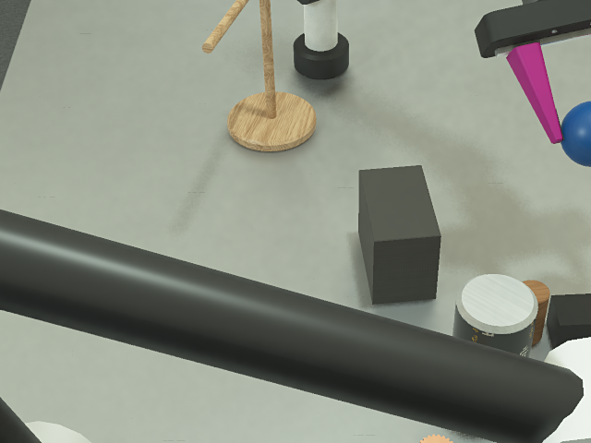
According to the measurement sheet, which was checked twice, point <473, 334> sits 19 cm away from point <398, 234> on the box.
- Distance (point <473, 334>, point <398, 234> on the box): 19 cm
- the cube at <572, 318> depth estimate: 117 cm
